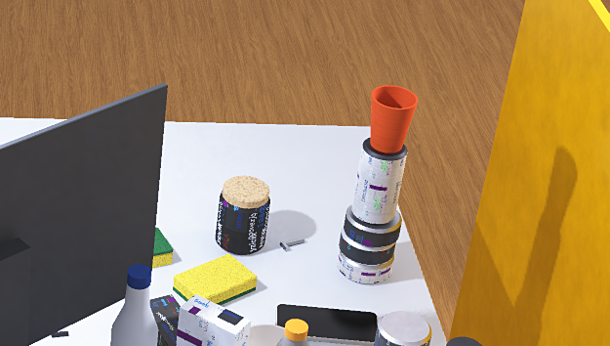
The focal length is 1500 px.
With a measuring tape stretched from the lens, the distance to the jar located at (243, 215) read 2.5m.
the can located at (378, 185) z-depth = 2.4m
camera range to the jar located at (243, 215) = 2.5m
